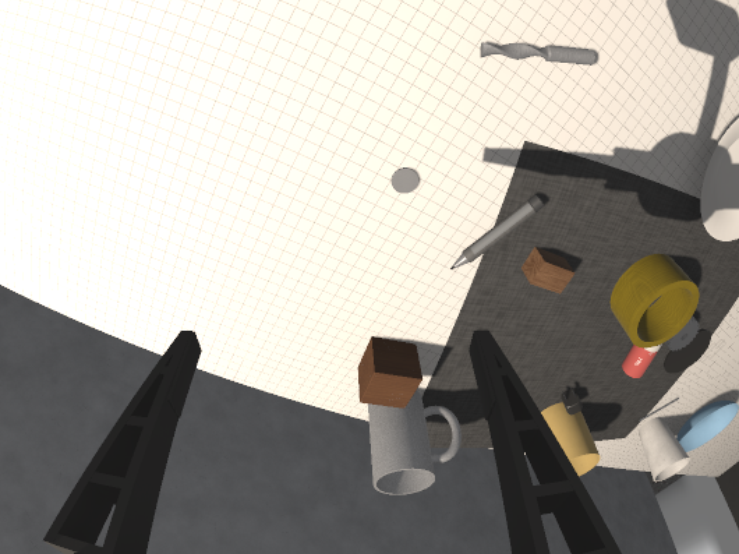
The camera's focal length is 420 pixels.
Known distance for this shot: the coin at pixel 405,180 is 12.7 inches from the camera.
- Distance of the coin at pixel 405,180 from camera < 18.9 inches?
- yes
